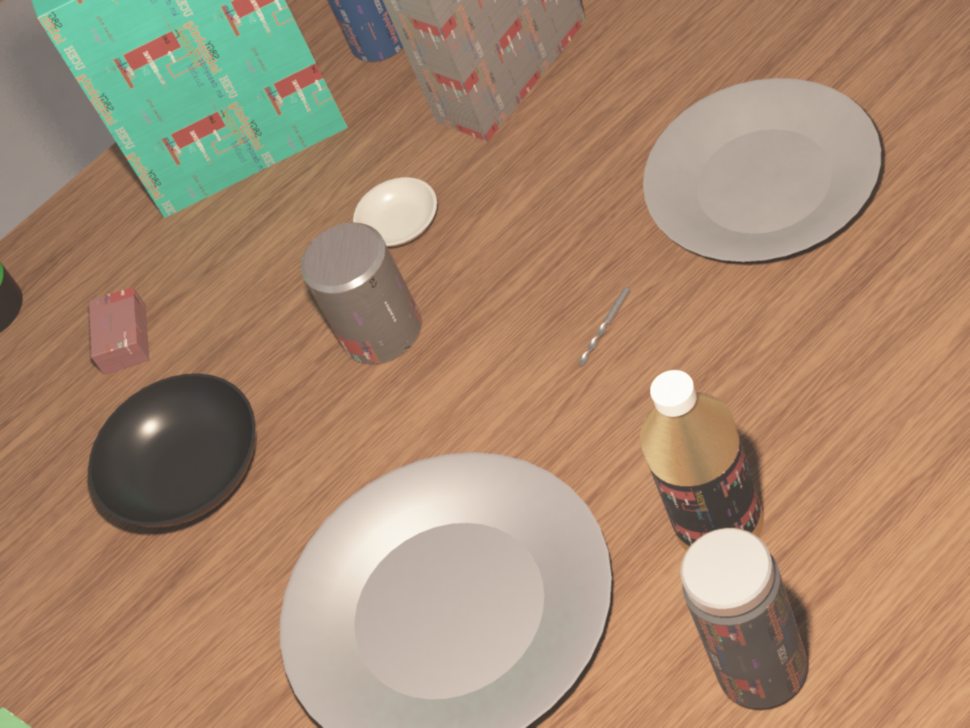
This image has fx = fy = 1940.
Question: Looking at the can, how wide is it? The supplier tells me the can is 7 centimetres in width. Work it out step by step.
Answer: Actual size = 7.0 cm (given)
So the width is 7.0 cm.
